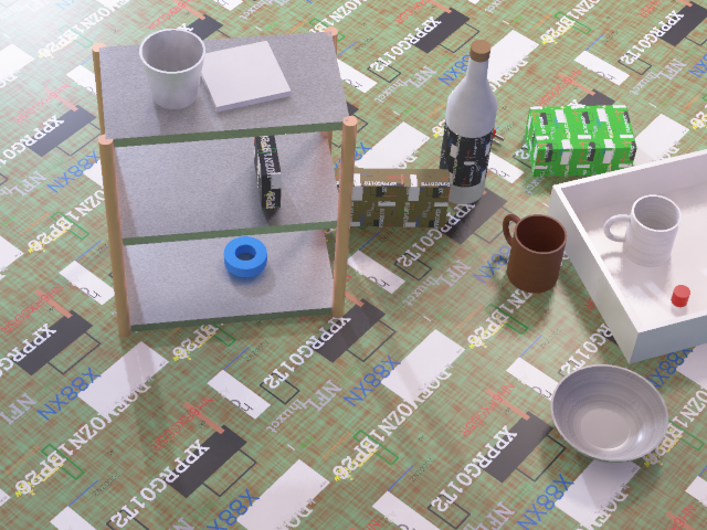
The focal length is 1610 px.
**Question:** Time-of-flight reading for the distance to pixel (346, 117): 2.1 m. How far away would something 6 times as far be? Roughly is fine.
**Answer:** 12.6 m

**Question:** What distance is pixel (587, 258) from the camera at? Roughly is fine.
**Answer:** approx. 2.4 m

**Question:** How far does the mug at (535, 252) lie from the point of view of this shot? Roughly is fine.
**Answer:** approx. 2.4 m

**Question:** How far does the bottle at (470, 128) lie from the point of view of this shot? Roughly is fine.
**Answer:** approx. 2.4 m

